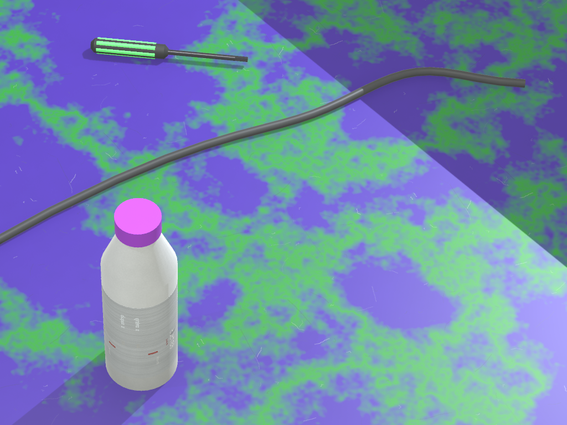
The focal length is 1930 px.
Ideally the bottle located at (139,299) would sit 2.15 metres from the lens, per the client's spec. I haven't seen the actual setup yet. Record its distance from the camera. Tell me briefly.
Roughly 1.24 metres from the viewpoint.
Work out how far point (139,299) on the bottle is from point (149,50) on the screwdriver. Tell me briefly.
It's about 0.33 metres.
